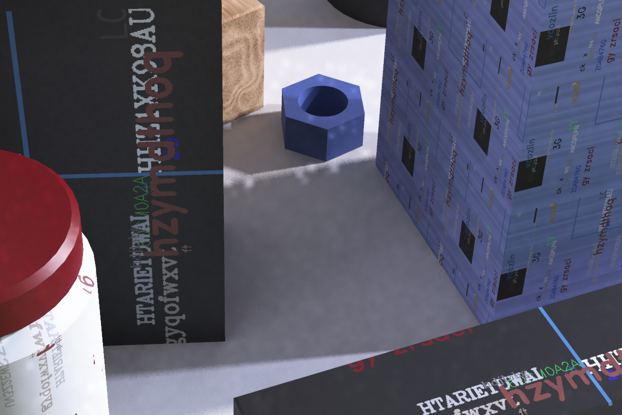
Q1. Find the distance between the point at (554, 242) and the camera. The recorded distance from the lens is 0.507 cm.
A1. 0.507 cm can't be right. It looks like about 0.507 m.

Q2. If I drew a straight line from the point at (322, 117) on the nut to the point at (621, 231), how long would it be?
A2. 0.137 m

